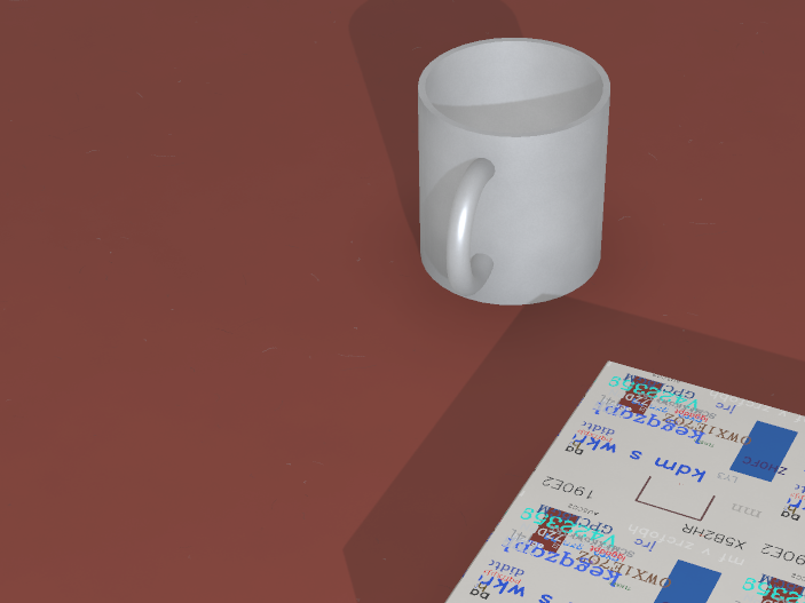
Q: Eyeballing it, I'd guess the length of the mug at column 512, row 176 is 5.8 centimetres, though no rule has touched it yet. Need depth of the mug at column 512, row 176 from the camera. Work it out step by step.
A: Physical span ≈ 11.6 cm
Edges: (514, 38), (514, 304)
Span in the image = 304 - 38 = 266 px
Focal length ≈ 1960 px
Depth = focal length * physical span / span in the image = 1960 * 11.6 / 266 = 85.5 cm
